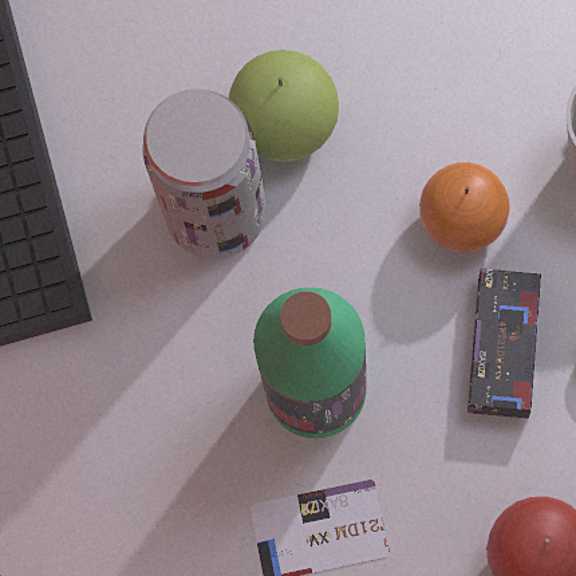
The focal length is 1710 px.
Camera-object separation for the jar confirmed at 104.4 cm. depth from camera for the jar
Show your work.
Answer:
Depth = 104.4 cm (from the question)
So the depth is 104.4 cm.
